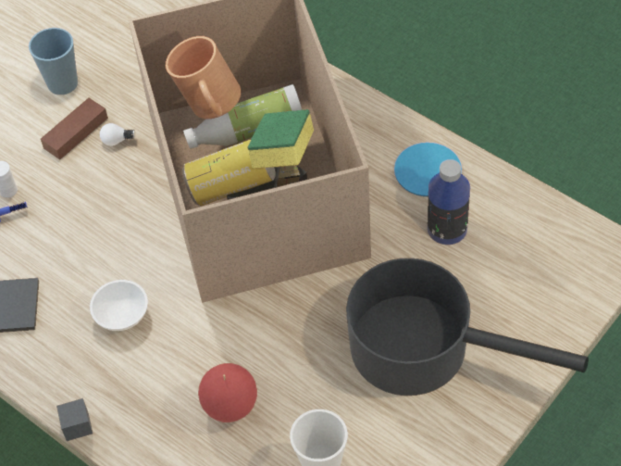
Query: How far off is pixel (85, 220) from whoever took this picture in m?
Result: 2.1 meters
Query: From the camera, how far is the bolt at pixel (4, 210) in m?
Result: 2.09 meters
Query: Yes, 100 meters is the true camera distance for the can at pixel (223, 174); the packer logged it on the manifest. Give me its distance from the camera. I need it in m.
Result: It looks closer to 1.94 meters, so I'd double-check that 100 meters.
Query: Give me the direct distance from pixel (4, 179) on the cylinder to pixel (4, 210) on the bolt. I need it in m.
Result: 0.05 meters
